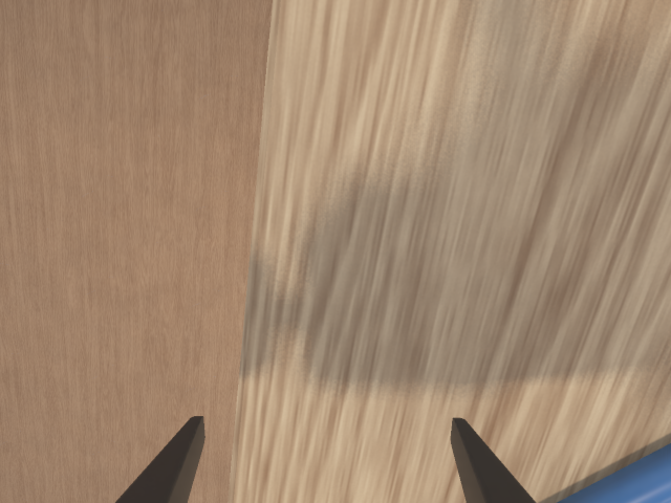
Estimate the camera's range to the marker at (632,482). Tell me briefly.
16.4 cm, roughly.
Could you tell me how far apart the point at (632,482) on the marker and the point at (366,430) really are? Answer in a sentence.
I'd say 8 cm.
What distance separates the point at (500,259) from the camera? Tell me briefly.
Roughly 14.6 cm from the viewpoint.
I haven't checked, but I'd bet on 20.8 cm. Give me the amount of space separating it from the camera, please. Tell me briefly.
Roughly 14.6 cm.
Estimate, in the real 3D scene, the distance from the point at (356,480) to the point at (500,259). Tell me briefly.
Around 8.4 cm.
